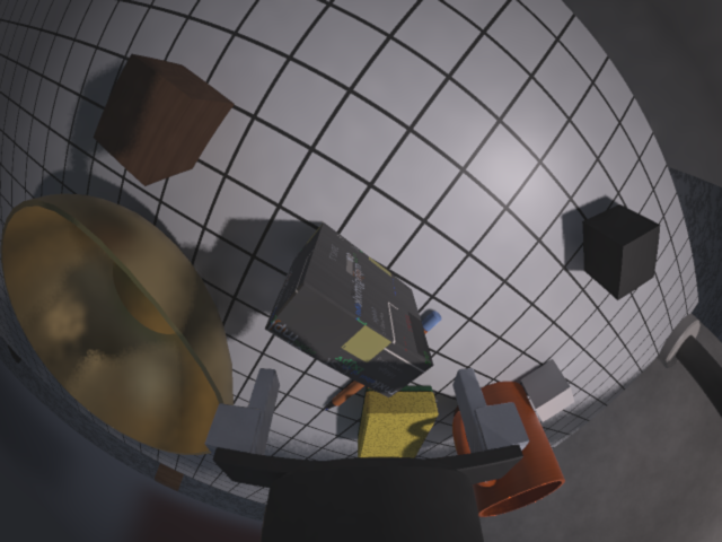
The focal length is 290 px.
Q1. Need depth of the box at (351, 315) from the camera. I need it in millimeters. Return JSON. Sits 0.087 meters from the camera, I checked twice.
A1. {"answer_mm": 87}

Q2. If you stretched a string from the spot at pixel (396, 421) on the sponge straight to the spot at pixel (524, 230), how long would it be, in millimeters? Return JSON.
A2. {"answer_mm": 135}

